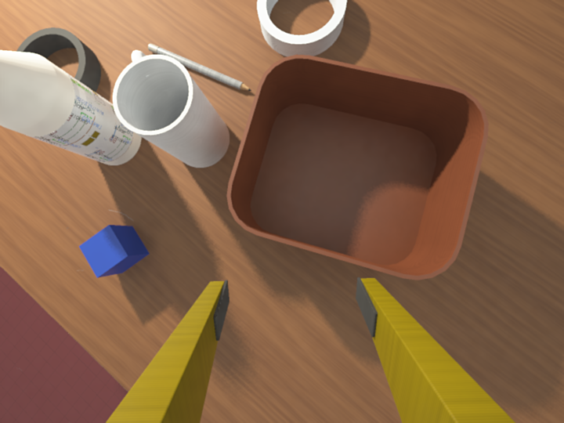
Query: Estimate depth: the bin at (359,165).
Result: approximately 11.6in
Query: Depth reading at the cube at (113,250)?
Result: approximately 10.8in
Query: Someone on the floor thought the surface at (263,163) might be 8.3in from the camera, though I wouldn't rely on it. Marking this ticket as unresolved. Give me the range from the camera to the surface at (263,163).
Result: approximately 12in
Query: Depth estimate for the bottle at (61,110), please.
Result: approximately 8.8in
